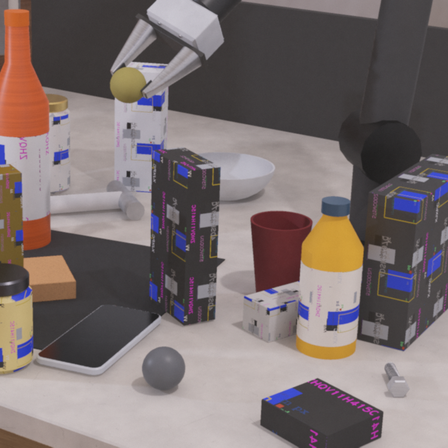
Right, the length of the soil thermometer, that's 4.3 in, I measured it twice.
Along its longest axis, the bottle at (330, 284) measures 6.8 in.
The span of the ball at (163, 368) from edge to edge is 1.6 in.
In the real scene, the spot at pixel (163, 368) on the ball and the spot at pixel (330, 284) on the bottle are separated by 7.9 in, point to point.
